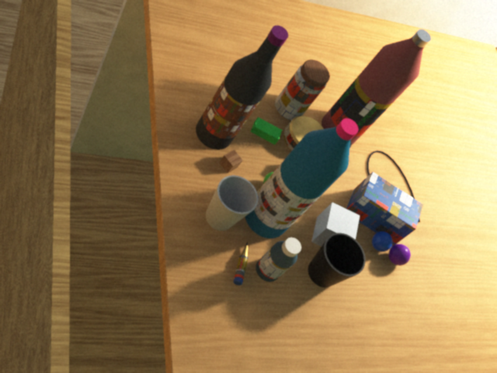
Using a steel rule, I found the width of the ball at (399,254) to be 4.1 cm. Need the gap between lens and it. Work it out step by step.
Actual size ≈ 4.1 cm, as given
Endpoints: (388, 254), (410, 254)
Size in the image = 410 - 388 = 22 px
Focal length ≈ 710 px
Distance = focal length × actual size / size in the image = 710 × 4.1 / 22 = 132.3 cm
